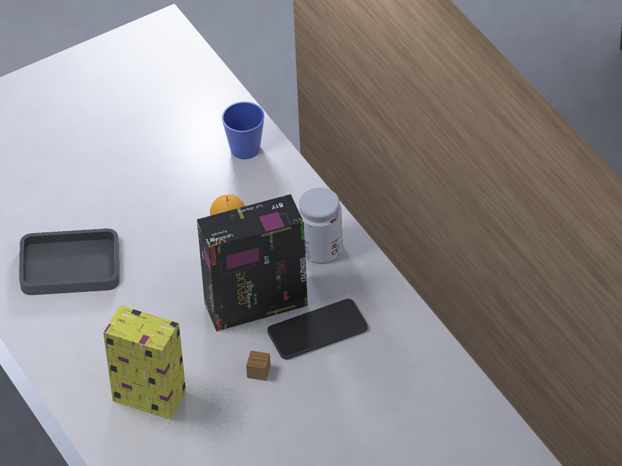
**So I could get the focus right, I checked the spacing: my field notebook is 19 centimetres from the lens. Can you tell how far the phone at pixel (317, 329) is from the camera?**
~420 centimetres

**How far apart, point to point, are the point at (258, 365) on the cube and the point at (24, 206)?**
~55 centimetres

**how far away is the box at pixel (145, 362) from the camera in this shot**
~401 centimetres

